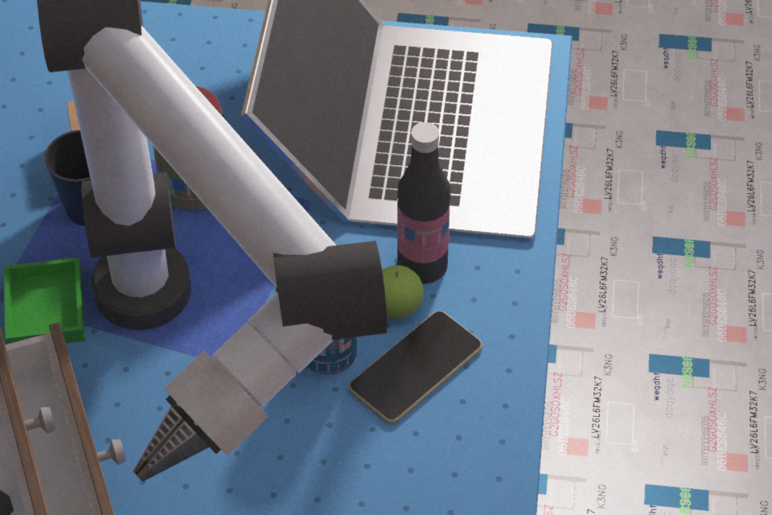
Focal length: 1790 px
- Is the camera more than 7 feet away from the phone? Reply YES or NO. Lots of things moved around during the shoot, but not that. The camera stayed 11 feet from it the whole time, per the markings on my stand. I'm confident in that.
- YES
